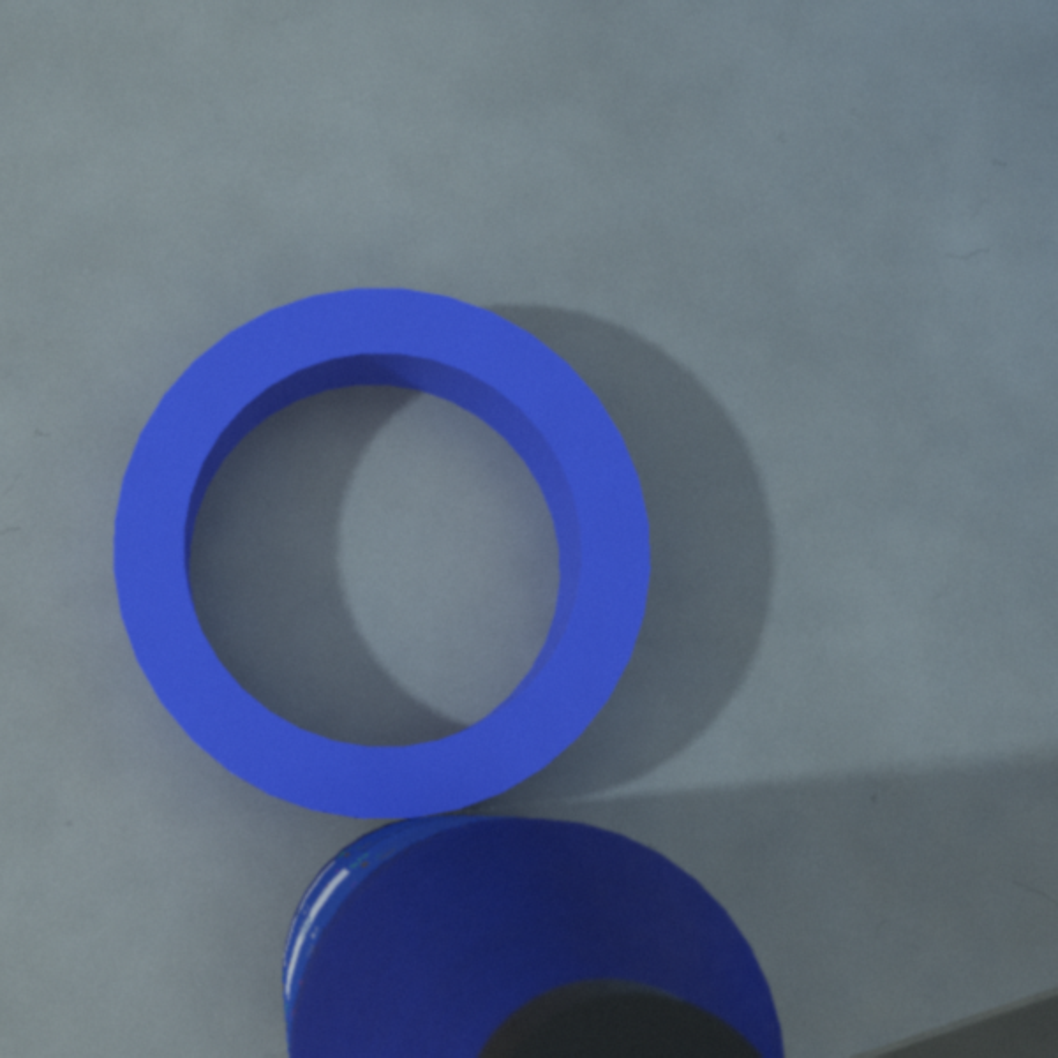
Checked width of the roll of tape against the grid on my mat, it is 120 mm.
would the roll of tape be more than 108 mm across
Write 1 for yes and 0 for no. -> 1
